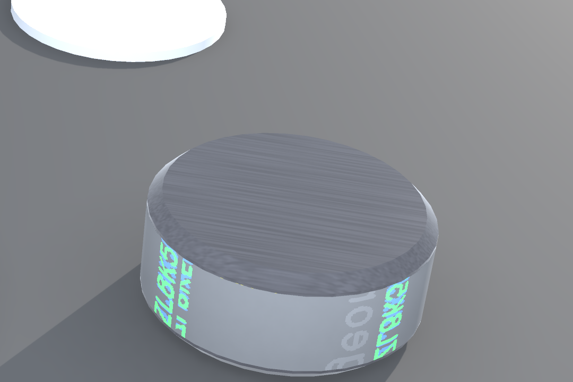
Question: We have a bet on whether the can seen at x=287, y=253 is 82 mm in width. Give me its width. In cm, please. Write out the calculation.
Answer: Depth ≈ 44.1 cm
Edge pixels: (144, 226), (428, 283)
Span in pixels = sqrt((428 - 144)^2 + (283 - 226)^2) = 290 px
Focal length ≈ 1550 px
Real span = depth * span in pixels / focal length = 44.1 * 290 / 1550 = 8.3 cm
